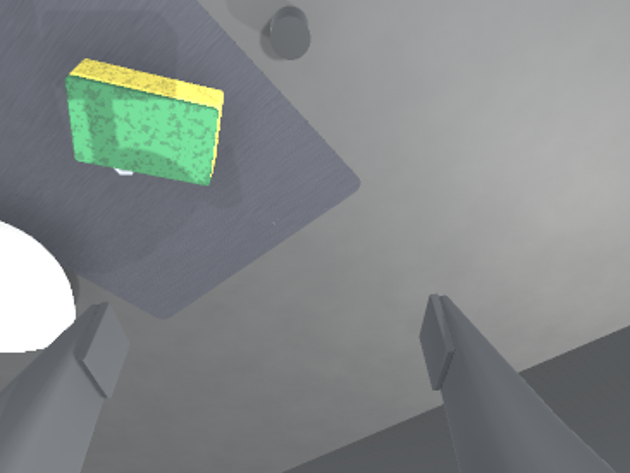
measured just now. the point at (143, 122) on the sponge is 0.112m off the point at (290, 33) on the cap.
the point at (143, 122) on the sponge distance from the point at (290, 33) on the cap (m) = 0.112
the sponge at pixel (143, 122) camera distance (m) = 0.287
